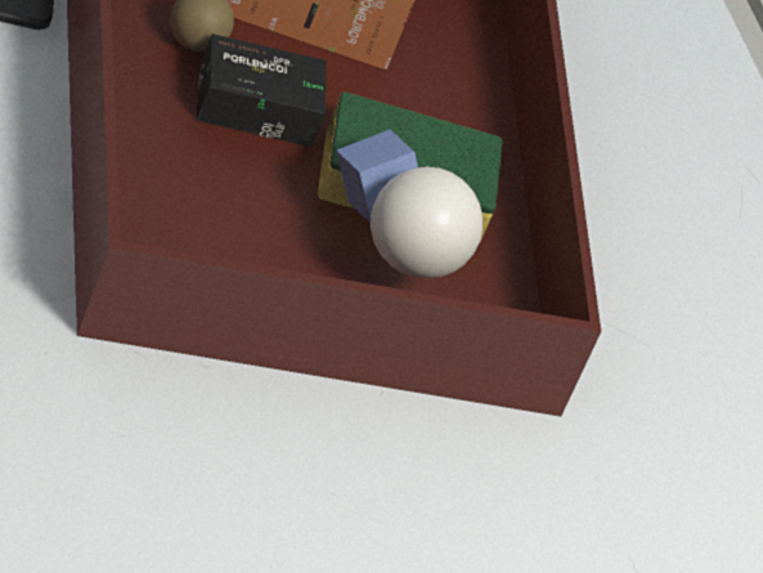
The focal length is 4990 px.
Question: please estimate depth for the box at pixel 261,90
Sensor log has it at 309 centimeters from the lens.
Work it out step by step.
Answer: Distance from the camera ≈ 309.0 cm (given)
So the depth is 309.0 cm.
